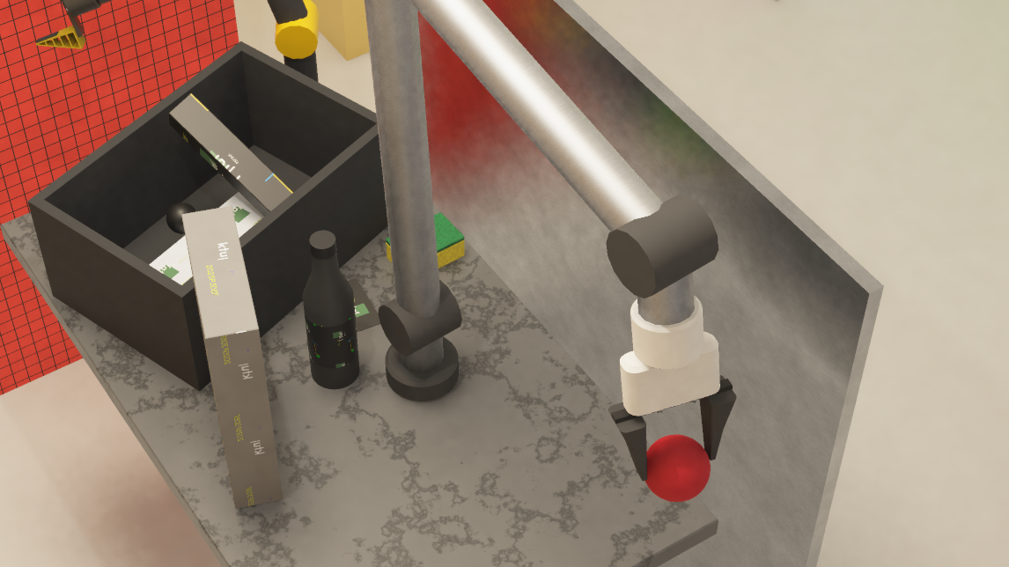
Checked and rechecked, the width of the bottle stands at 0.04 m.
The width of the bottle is 0.04 m.
